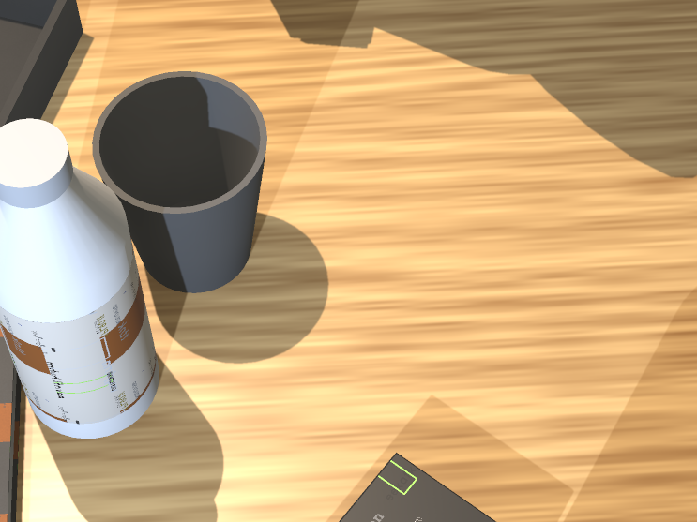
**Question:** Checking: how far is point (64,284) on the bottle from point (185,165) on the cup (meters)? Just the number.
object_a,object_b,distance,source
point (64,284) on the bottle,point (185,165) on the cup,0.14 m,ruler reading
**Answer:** 0.14

